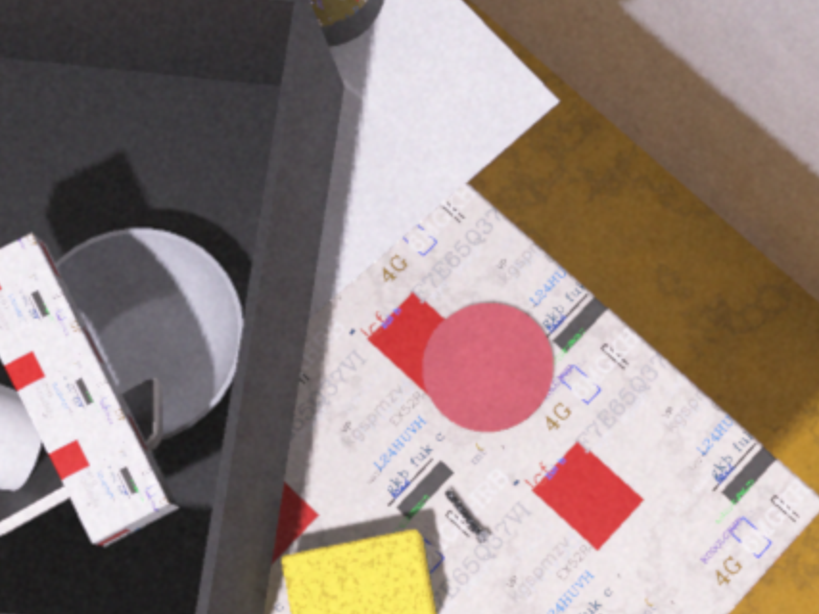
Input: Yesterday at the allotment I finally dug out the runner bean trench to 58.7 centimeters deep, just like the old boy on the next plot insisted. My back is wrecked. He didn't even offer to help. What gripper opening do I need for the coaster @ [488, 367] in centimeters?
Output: around 8.8 centimeters
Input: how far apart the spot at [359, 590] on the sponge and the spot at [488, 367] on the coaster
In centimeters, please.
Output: around 17.3 centimeters
